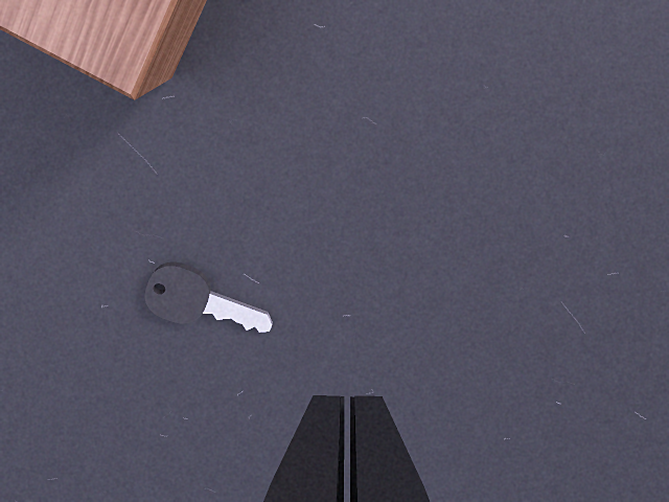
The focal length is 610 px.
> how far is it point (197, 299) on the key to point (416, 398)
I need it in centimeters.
Approximately 8.8 centimeters.
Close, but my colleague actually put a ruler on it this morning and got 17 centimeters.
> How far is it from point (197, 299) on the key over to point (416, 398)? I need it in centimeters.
17 centimeters.
